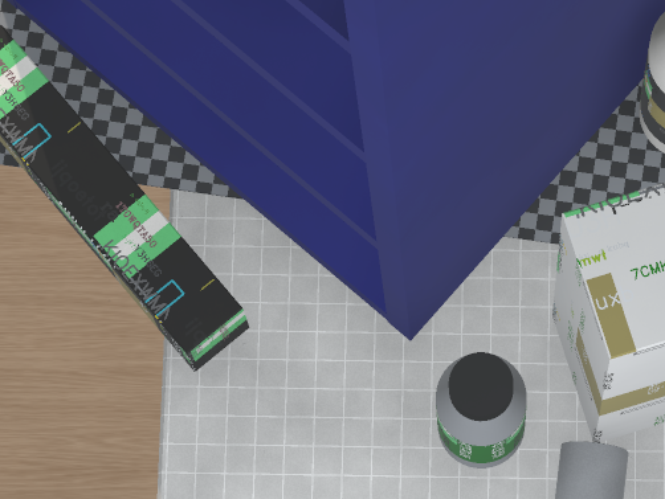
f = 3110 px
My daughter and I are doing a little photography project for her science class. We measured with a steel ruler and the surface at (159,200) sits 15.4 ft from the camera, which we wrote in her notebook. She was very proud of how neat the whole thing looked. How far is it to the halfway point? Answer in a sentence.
That would be 7.7 ft.
